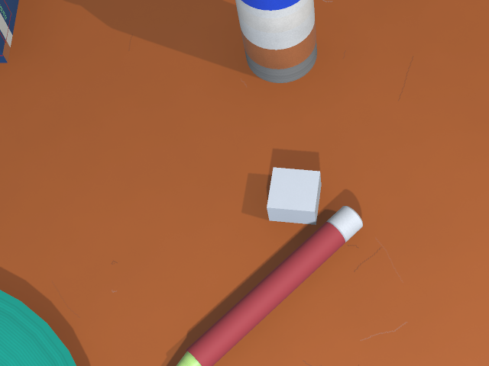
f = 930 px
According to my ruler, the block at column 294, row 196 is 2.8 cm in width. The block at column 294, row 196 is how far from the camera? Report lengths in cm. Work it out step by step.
Real span = 2.8 cm (as stated)
Edge pixels: (268, 193), (319, 198)
Span in the image = √((319 − 268)² + (198 − 193)²) = 51 px
Depth = focal length × real span / span in the image = 930 × 2.8 / 51 = 51.1 cm
